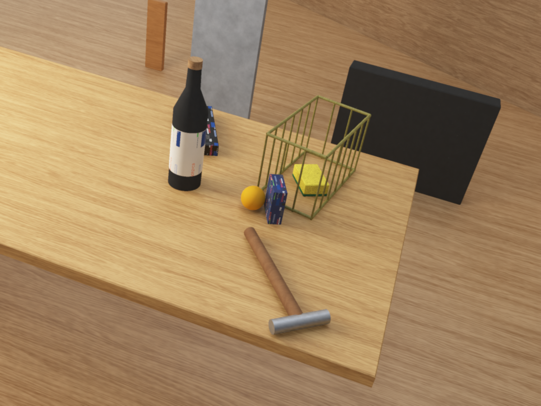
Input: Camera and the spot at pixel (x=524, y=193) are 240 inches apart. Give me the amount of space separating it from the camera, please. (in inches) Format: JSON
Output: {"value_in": 240}
